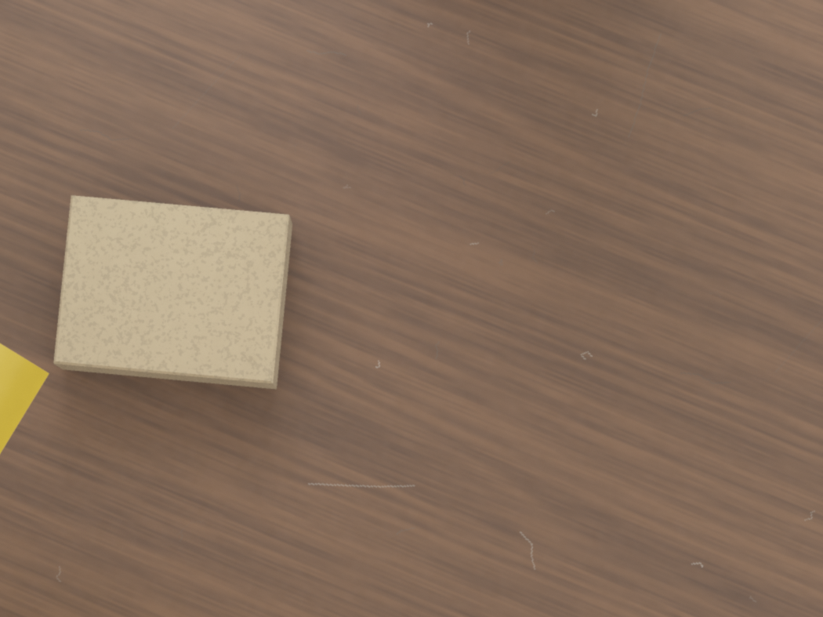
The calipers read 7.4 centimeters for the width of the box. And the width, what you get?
7.4 centimeters
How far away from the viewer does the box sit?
92.8 centimeters
